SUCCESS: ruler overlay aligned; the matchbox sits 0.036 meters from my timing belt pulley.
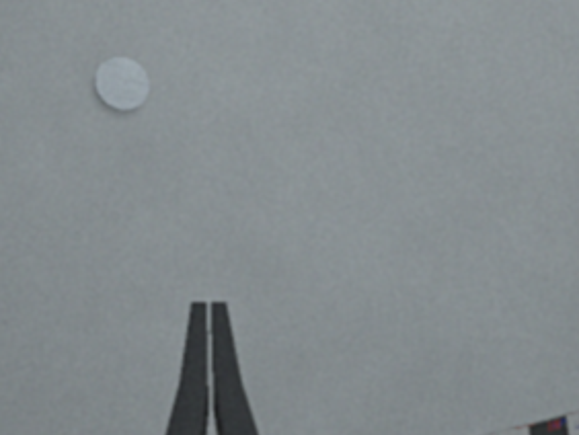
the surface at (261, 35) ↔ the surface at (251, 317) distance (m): 0.138
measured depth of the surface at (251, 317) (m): 0.23
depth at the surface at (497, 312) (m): 0.308
